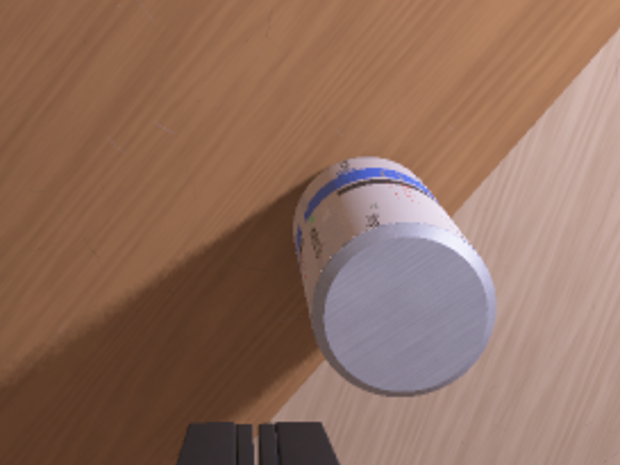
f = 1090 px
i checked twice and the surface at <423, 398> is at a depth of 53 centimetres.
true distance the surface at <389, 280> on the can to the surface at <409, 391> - 4 centimetres
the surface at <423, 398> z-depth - 53 centimetres
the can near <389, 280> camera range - 38 centimetres
